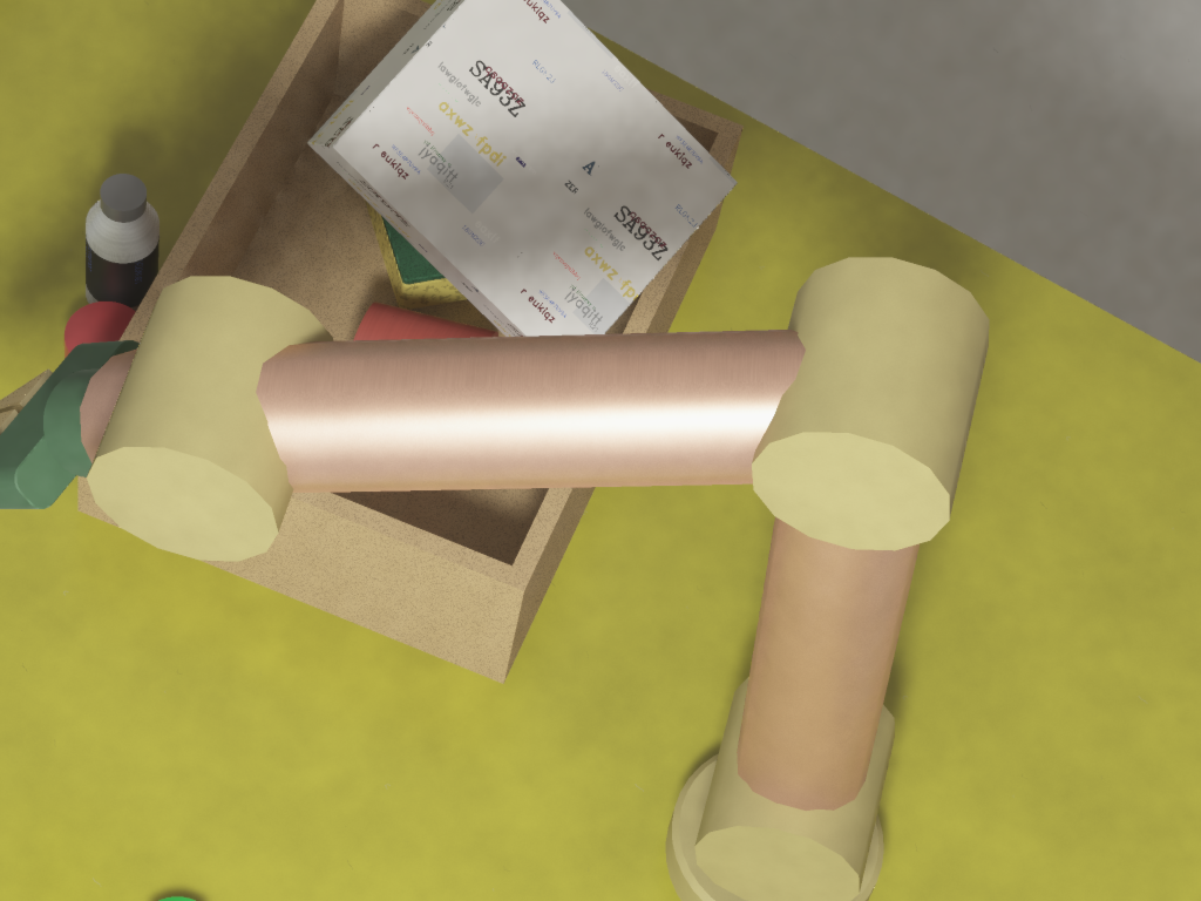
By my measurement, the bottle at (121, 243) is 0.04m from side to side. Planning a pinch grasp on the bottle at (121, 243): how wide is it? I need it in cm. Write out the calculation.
Physical size ≈ 4.0 cm (given)
So the width is 4.0 cm.
